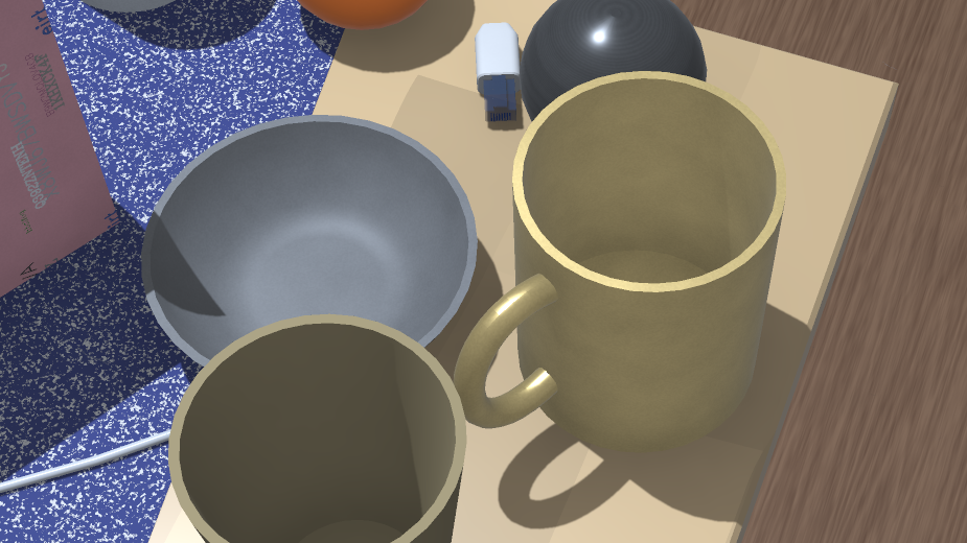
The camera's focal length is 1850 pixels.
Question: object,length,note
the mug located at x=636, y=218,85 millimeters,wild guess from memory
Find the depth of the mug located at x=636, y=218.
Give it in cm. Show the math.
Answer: Real size ≈ 12.5 cm
Endpoints: (591, 443), (658, 72)
Size in pixels = sqrt((658 - 591)^2 + (443 - 72)^2) = 377 px
Distance = focal length * real size / size in pixels = 1850 * 12.5 / 377 = 61.3 cm
